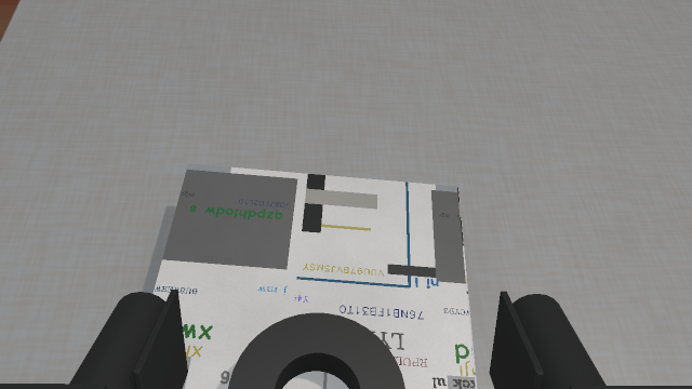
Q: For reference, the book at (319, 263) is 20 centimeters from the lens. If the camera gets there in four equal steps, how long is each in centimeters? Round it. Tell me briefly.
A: Going by the figure you gave, it's 5 centimeters.
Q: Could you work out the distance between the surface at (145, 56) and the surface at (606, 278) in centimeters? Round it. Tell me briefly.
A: I get 23 centimeters.
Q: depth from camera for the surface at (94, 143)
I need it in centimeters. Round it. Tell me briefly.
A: The camera is 26 centimeters from the surface at (94, 143).
